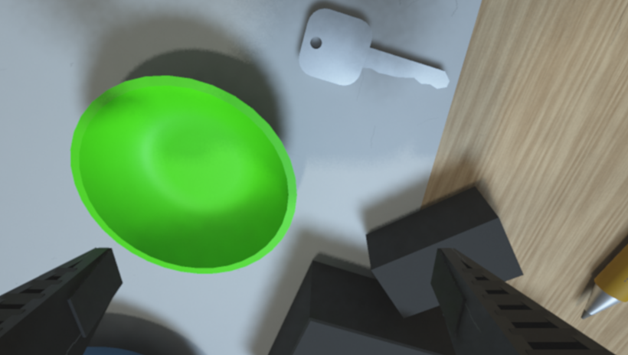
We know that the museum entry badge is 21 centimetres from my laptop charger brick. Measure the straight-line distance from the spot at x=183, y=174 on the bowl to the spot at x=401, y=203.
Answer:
Approx. 9.3 centimetres.
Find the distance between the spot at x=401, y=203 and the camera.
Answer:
Approx. 15.3 centimetres.
